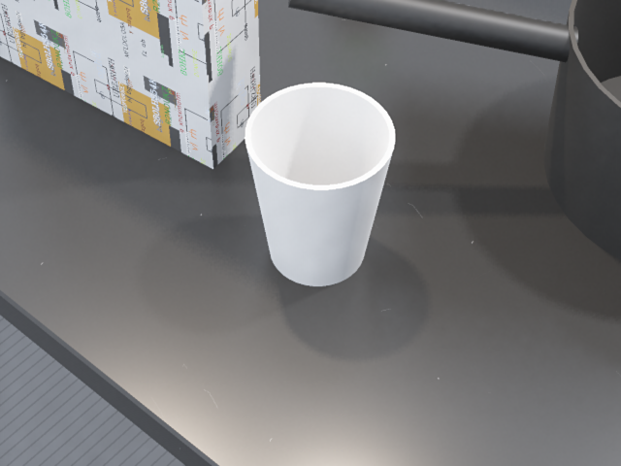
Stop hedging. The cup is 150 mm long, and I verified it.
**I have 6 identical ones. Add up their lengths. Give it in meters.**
0.9 m

